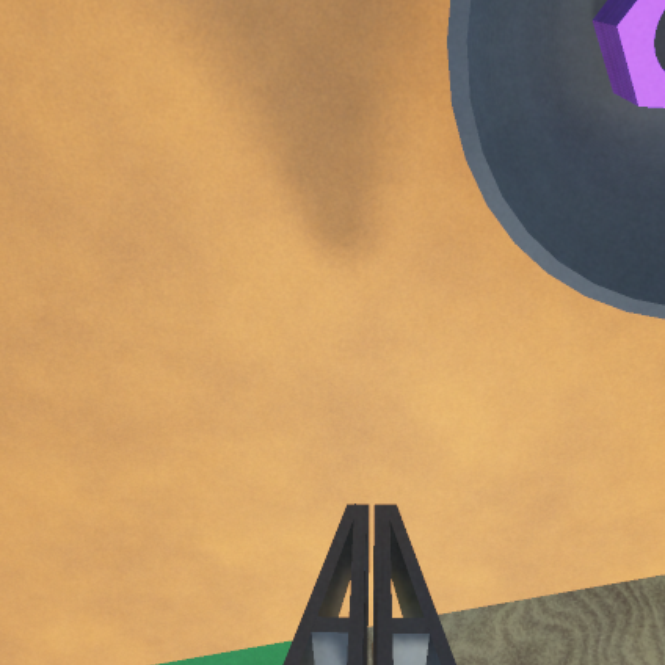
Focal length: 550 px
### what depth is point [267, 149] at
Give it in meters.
0.123

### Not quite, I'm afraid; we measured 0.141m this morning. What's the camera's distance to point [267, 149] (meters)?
0.141

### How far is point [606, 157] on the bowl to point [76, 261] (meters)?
0.147

